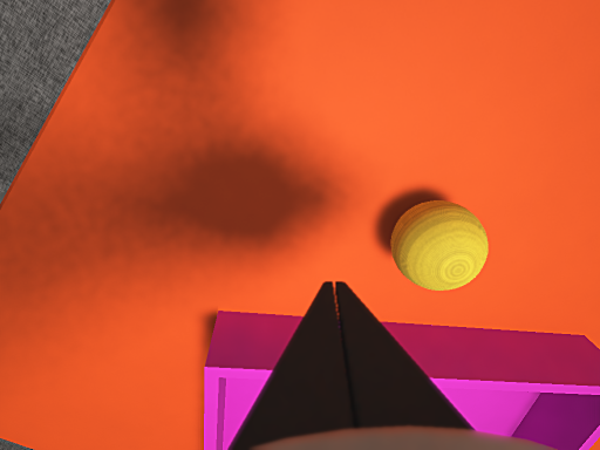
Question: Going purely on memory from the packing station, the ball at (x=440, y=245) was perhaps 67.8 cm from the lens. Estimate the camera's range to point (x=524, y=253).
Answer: 19.1 cm

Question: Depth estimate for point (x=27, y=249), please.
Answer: 17.3 cm

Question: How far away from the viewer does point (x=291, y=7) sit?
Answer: 13.1 cm

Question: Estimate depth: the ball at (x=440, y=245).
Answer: 13.9 cm

